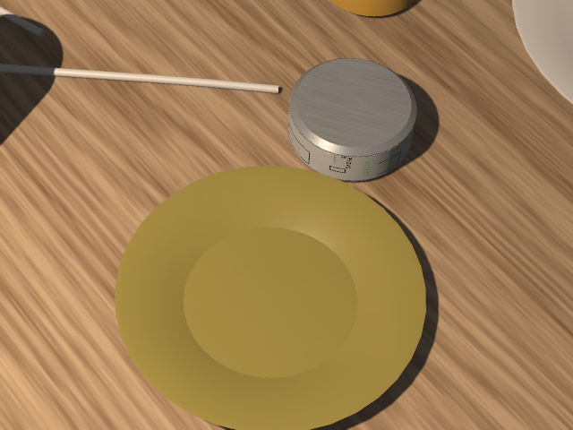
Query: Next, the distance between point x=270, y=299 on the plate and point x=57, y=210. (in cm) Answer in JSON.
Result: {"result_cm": 15.4}
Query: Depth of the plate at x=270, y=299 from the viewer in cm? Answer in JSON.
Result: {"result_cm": 71.8}
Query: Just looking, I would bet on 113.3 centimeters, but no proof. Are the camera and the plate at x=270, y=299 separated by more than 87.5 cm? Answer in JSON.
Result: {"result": false}
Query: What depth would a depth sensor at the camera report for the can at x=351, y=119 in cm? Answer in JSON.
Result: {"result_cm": 76.2}
